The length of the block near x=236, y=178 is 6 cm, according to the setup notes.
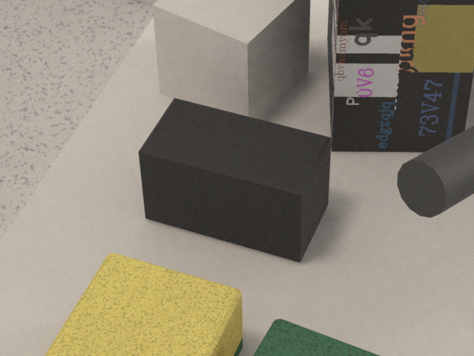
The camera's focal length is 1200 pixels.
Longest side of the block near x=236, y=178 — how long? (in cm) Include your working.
Real span = 6.0 cm (your figure)
No estimate is needed, so the answer is 6.0 cm.
